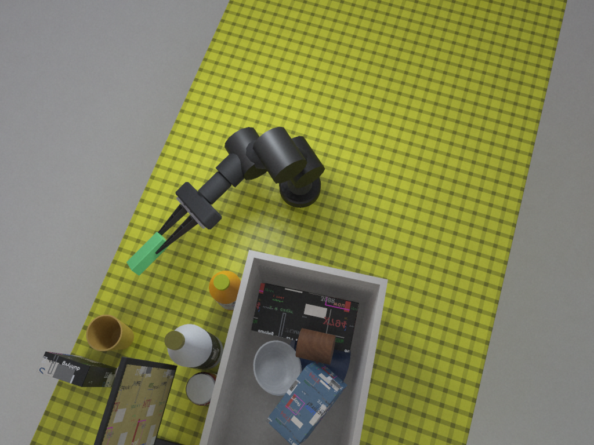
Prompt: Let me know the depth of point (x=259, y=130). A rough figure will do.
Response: Maybe 130cm.

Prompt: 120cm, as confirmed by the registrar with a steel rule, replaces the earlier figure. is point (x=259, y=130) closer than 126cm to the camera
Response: Yes.

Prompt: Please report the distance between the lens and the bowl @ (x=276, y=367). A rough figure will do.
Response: Depth: 95cm.

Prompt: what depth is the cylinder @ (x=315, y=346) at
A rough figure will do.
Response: 89cm from the camera.

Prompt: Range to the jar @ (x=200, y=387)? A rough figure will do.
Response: The depth is 94cm.

